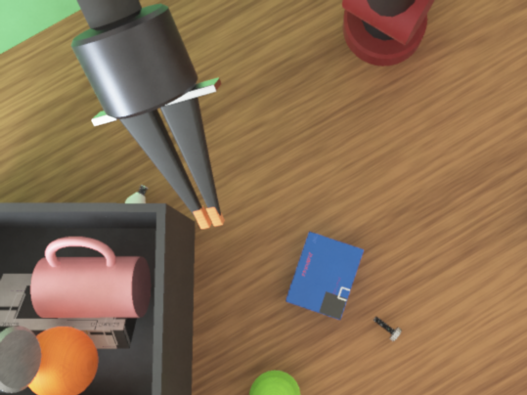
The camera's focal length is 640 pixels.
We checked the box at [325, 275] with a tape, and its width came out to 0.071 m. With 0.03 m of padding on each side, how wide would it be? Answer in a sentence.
That would be 0.131 m.
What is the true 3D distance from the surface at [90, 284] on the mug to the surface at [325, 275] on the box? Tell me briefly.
0.278 m
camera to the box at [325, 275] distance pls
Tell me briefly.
0.799 m from the camera.
